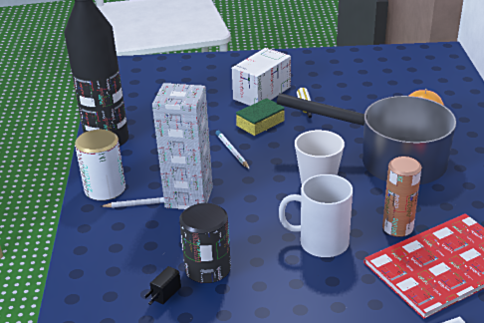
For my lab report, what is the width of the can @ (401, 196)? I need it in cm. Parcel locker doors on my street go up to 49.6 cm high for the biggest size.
5 cm
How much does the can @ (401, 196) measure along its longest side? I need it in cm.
14 cm
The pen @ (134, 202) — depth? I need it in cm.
136.2 cm
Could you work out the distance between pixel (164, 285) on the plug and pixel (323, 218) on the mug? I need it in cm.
26.8 cm
